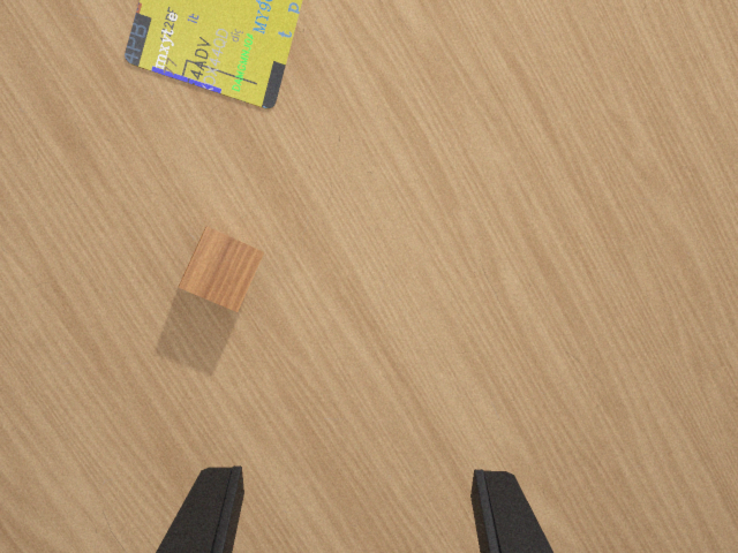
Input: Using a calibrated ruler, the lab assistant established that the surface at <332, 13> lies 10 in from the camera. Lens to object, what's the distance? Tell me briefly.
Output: You said it's 10 in.
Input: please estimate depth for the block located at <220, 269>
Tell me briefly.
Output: 9 in from the camera.
